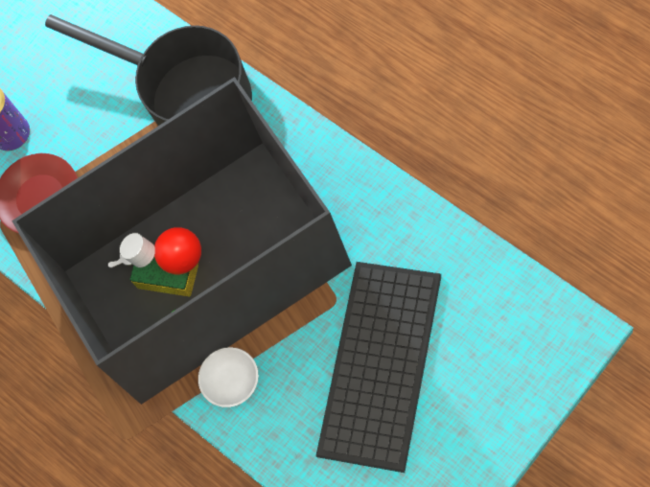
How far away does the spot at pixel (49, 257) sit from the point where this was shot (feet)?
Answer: 7
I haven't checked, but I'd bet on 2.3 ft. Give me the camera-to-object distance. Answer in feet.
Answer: 7
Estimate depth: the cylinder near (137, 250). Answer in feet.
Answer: 6.8
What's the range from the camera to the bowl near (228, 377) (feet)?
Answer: 6.9
